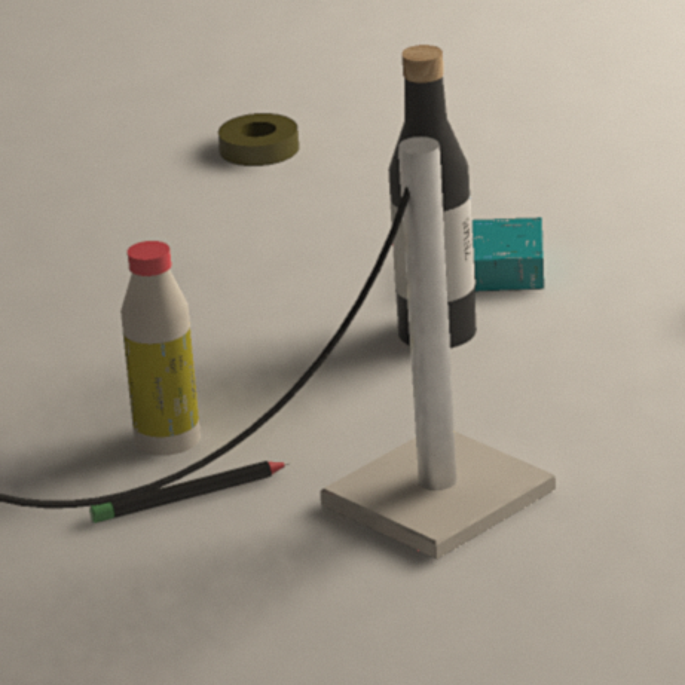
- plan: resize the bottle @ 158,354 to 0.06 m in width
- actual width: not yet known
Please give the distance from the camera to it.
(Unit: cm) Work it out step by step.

Physical size ≈ 4.6 cm
Edge pixels: (126, 351), (191, 344)
Apparent size = √((191 - 126)² + (351 - 344)²) = 65 px
Focal length ≈ 3290 px
Distance = focal length × physical size / apparent size = 3290 × 4.6 / 65 = 232.8 cm
